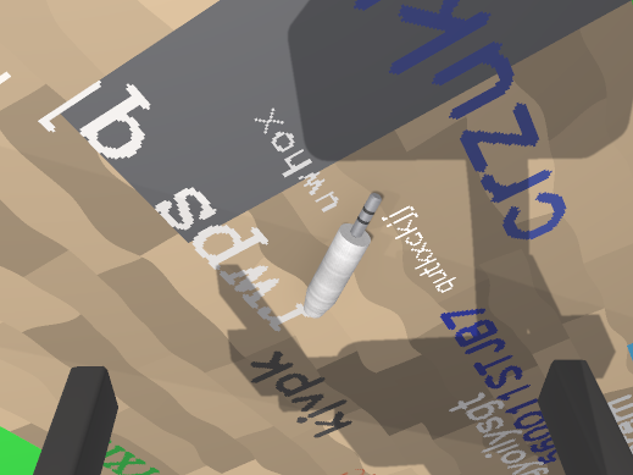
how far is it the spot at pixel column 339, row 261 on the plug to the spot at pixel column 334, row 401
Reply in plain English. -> My estimate is 7.9 cm.
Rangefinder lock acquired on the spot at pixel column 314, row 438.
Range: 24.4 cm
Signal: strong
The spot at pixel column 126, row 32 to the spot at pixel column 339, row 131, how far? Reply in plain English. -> 5.6 cm
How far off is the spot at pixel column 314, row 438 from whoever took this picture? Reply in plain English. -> I'll go with the given 24.4 cm.
